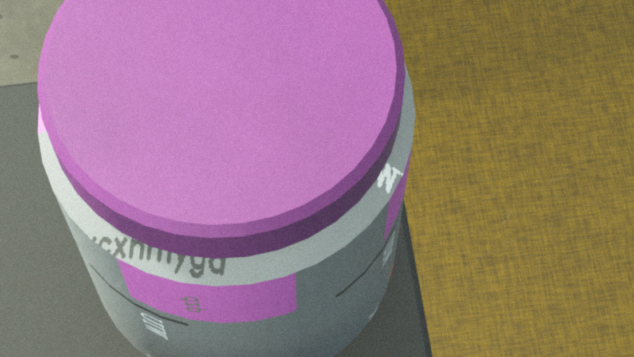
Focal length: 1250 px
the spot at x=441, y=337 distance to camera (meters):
1.033
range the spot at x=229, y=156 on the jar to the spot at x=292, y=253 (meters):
0.026
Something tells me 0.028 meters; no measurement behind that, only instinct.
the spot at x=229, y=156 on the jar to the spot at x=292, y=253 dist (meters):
0.026
